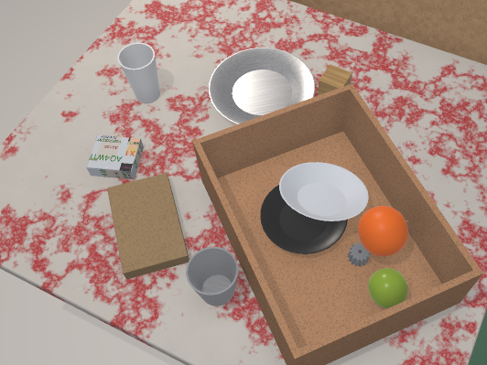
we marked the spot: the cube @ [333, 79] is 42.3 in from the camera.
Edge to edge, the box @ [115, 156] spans 3.6 in.
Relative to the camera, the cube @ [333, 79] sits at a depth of 42.3 in.
